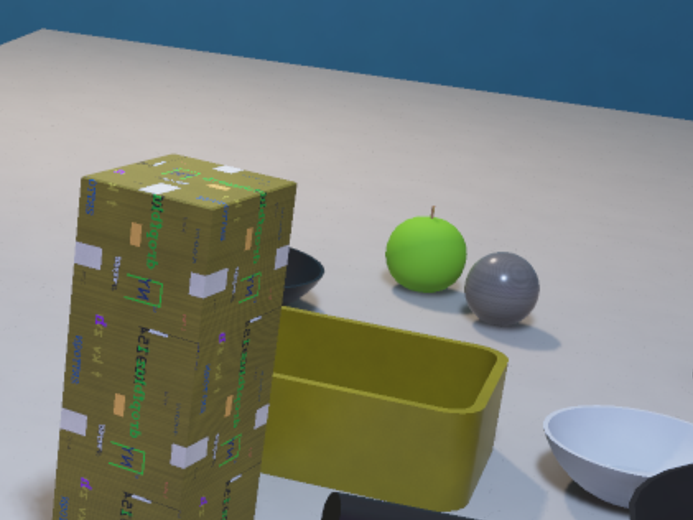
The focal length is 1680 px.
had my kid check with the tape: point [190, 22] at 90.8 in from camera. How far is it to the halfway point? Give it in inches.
45.4 in

